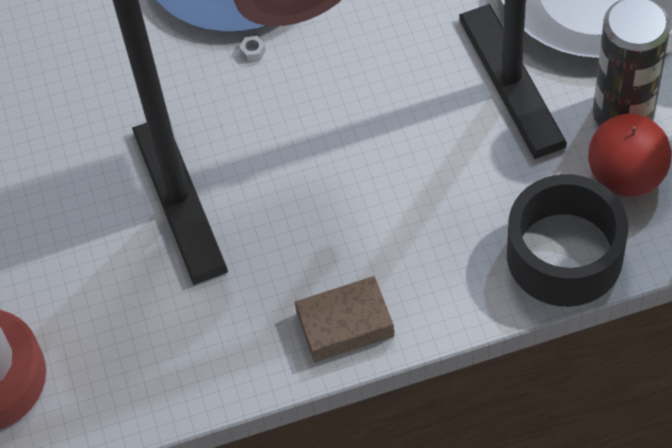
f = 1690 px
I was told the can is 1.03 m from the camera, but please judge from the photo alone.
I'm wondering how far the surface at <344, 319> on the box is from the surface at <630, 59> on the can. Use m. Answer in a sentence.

They're about 0.3 m apart.

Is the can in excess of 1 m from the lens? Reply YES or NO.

YES

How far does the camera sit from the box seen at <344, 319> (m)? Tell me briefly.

1.32 m from the camera.

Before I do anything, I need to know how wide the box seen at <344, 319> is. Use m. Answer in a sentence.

That'd be about 0.07 m.

